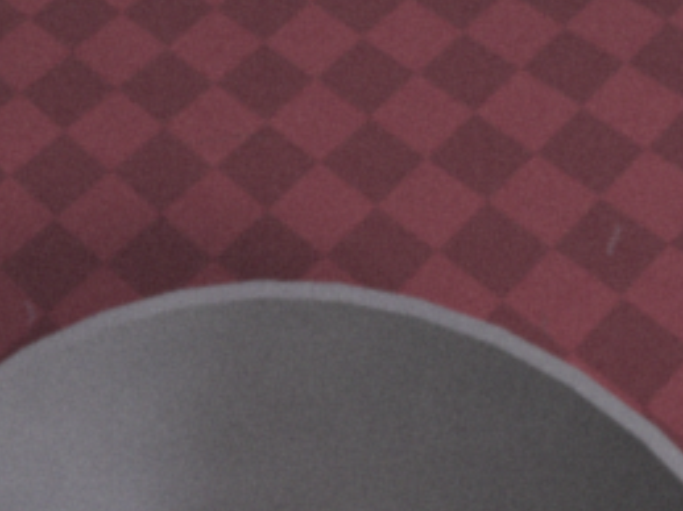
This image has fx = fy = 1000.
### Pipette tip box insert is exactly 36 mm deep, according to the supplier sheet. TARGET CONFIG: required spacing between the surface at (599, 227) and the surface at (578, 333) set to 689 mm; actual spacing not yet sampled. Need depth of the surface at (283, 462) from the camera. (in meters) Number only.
0.174

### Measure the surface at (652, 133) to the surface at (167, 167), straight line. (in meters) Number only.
0.105

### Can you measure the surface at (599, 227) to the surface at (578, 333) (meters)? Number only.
0.025

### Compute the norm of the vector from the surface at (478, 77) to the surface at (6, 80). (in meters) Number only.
0.11

